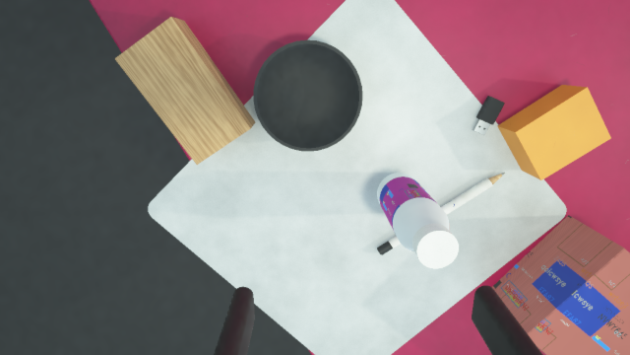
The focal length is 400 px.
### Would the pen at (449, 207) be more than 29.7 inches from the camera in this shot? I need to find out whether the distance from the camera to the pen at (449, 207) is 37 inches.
no

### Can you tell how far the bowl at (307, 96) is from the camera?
14.6 inches

